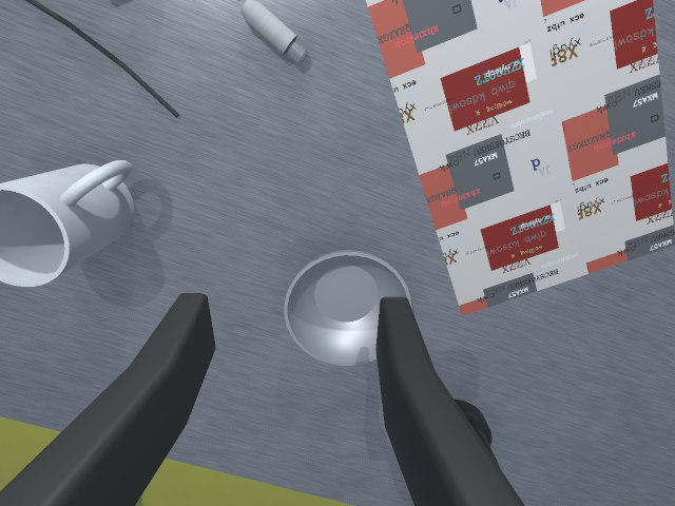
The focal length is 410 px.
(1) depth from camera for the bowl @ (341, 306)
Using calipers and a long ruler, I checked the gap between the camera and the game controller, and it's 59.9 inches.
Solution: 15.7 inches
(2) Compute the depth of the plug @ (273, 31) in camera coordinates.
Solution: 12 inches
